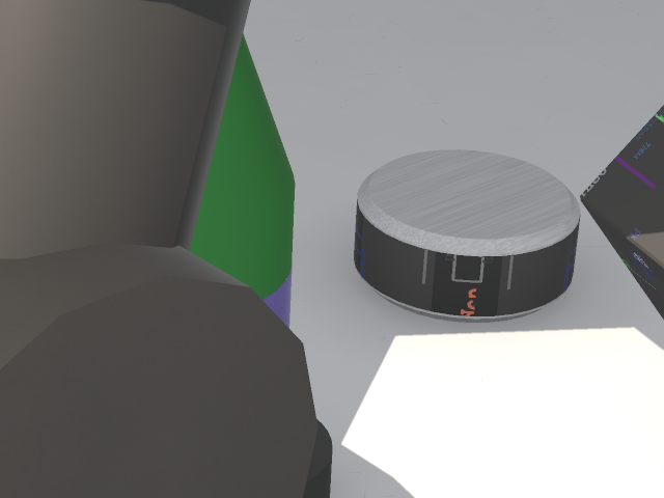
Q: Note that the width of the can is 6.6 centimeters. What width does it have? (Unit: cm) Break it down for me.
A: True size ≈ 6.6 cm (given)
There's nothing to calculate: the width is 6.6 cm.
